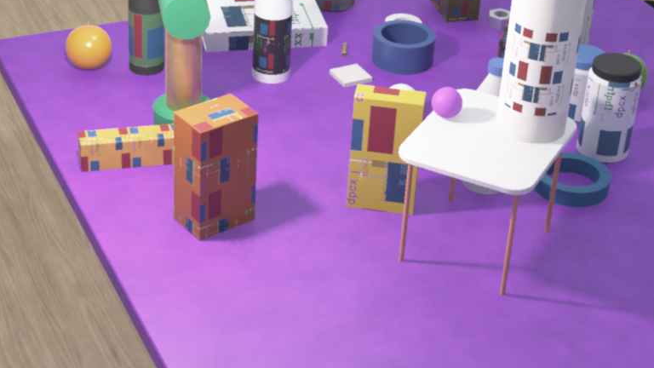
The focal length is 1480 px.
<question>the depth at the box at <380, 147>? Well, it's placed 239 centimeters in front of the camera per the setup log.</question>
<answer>239 centimeters</answer>
